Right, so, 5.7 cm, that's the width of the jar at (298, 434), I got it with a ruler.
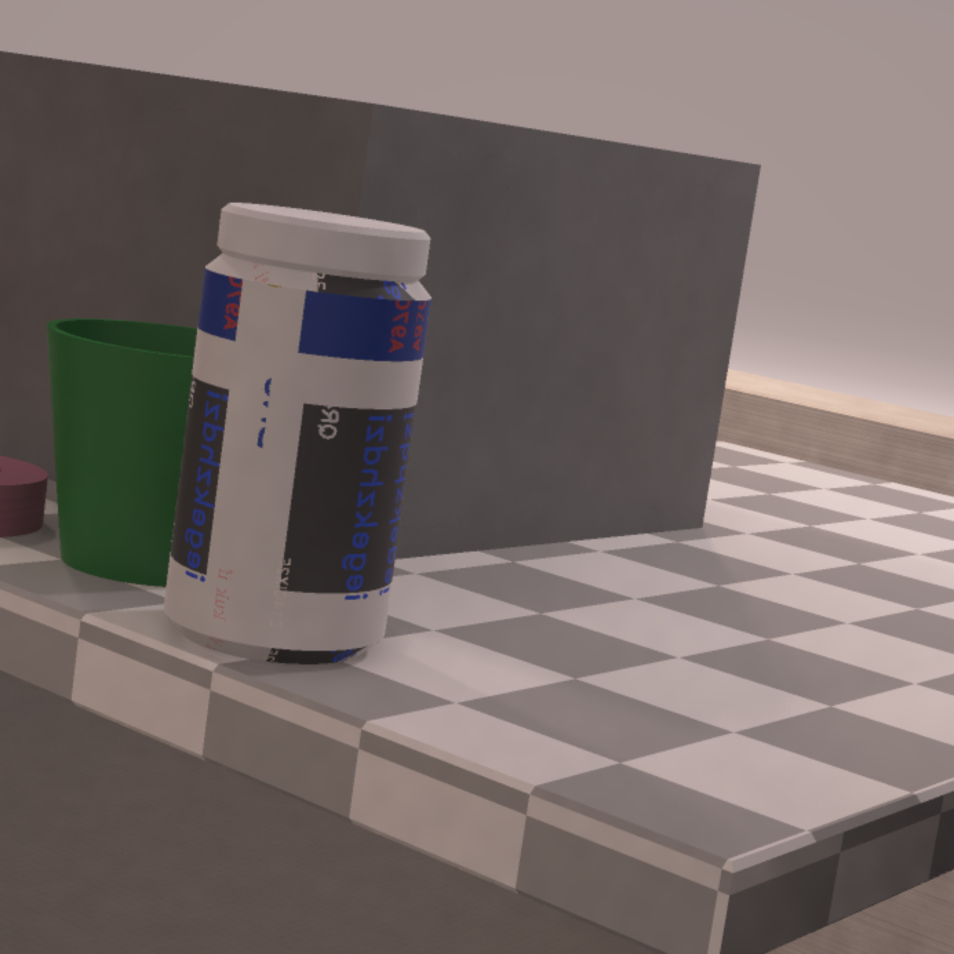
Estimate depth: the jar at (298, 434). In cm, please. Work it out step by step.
Physical size = 5.7 cm, as given
Opposite edges: (186, 421), (409, 452)
Size in pixels = √((409 − 186)² + (452 − 421)²) = 225 px
Focal length ≈ 2030 px
Distance from the camera = focal length × physical size / size in pixels = 2030 × 5.7 / 225 = 51.4 cm
